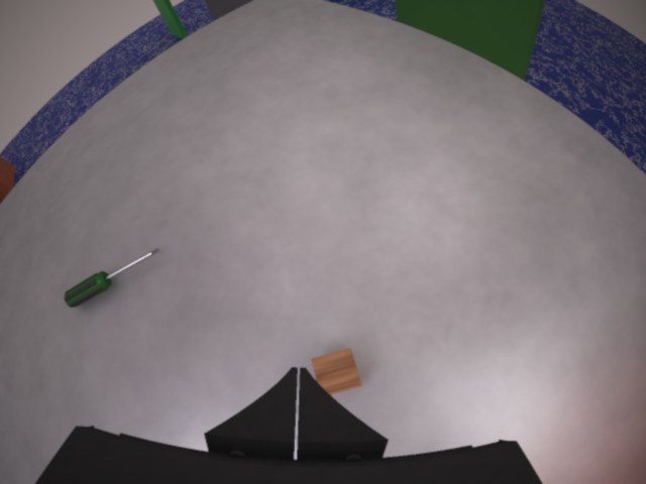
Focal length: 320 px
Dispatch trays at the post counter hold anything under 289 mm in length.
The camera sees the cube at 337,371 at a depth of 226 mm.
